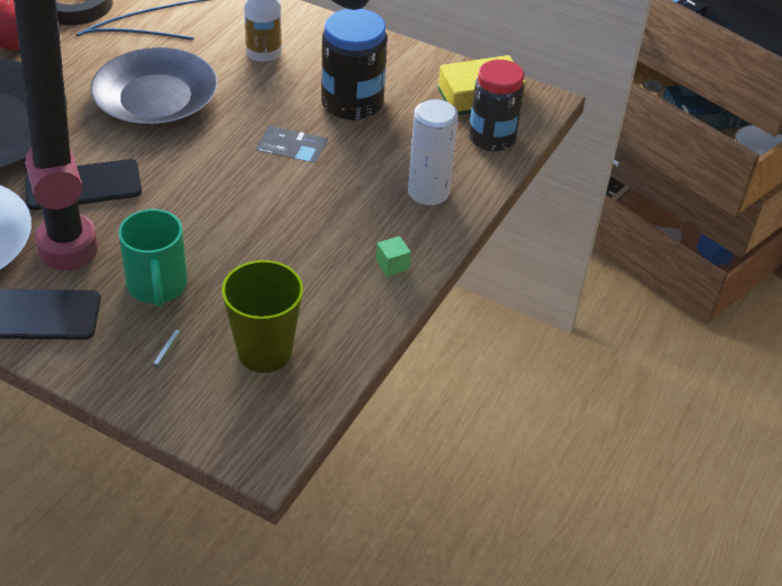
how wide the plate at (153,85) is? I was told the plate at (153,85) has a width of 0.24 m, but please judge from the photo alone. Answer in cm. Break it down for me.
Depth ≈ 171.3 cm
Endpoints: (90, 85), (215, 85)
Size in the image = 215 − 90 = 125 px
Focal length ≈ 1220 px
Real size = depth × size in the image ÷ focal length = 171.3 × 125 ÷ 1220 = 17.6 cm
